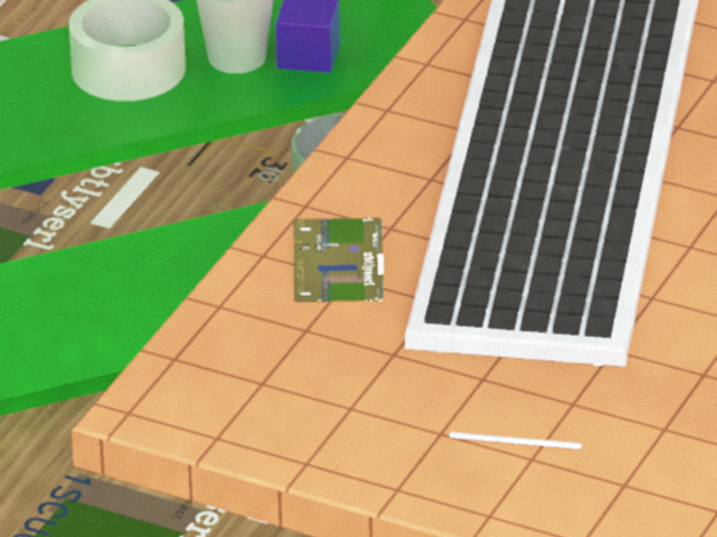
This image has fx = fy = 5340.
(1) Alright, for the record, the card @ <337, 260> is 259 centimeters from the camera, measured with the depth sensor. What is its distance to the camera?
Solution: 259 centimeters
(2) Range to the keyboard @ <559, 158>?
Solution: About 264 centimeters
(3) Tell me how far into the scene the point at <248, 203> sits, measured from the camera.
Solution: About 391 centimeters
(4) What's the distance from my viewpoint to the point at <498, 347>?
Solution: About 252 centimeters
